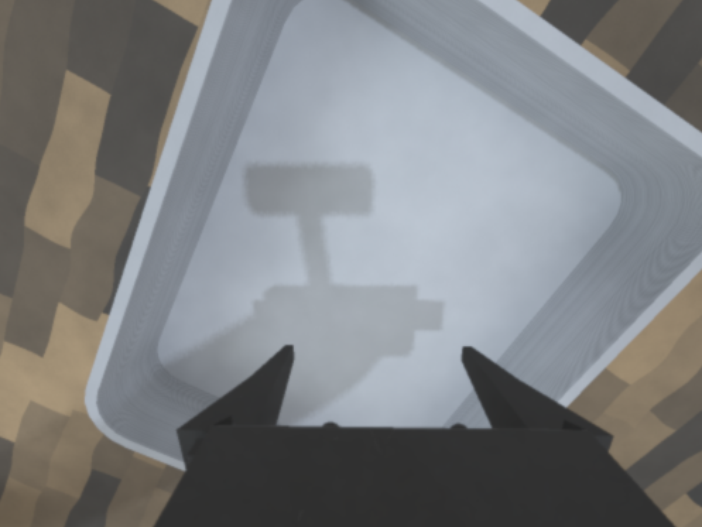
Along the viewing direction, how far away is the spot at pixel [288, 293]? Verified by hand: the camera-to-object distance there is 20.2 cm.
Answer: 20.2 cm
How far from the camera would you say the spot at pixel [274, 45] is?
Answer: 15.6 cm
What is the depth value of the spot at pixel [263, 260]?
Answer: 19.5 cm
